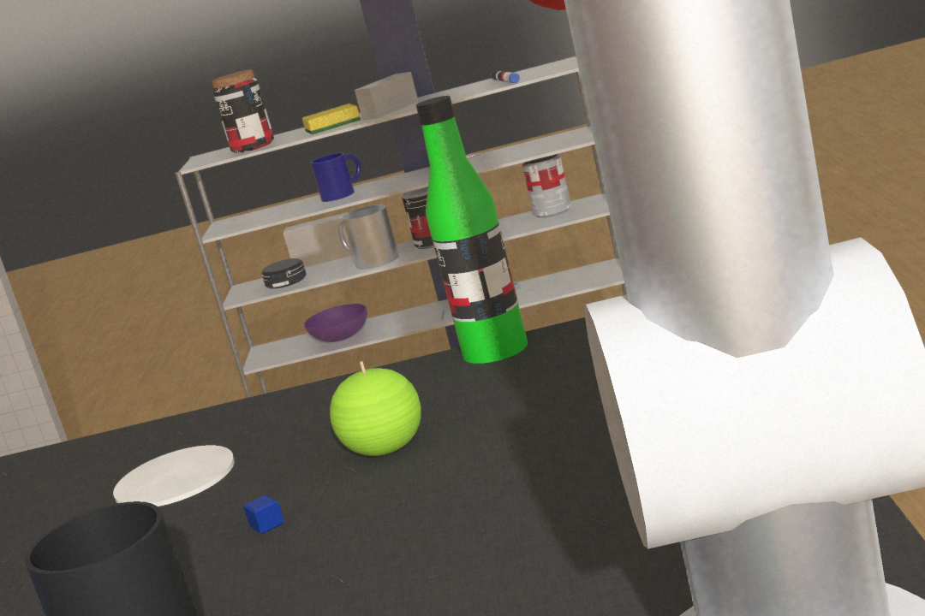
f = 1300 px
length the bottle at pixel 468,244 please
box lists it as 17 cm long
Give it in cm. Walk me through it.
Actual size = 17.0 cm (from the question)
No estimate is needed, so the answer is 17.0 cm.
